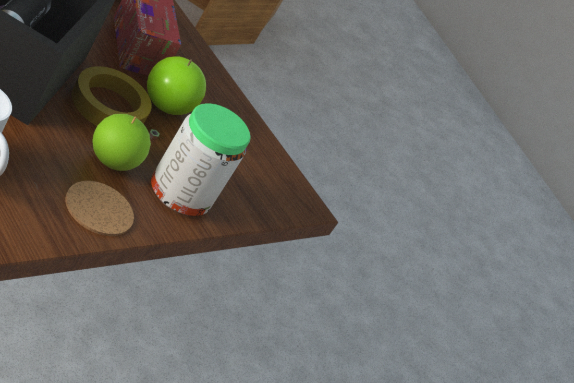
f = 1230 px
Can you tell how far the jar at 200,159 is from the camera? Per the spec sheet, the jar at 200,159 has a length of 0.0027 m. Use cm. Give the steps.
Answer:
0.0027 m can't be right, so I'll go by the picture.
Physical size ≈ 14.5 cm
Opposite edges: (170, 208), (230, 111)
Size in the image = √((230 − 170)² + (208 − 111)²) = 114 px
Depth = focal length × physical size ÷ size in the image = 1230 × 14.5 ÷ 114 = 156.4 cm
